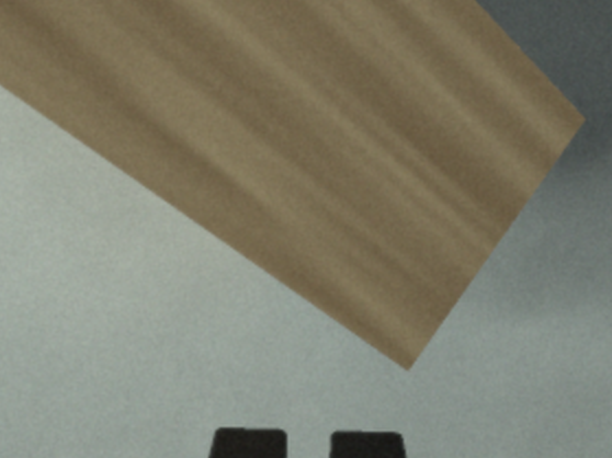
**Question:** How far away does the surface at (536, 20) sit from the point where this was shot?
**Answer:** approx. 16 cm

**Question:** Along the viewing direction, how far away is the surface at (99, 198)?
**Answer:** approx. 13.5 cm

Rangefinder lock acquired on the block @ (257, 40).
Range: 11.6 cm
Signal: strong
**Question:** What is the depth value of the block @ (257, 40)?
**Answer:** 11.6 cm

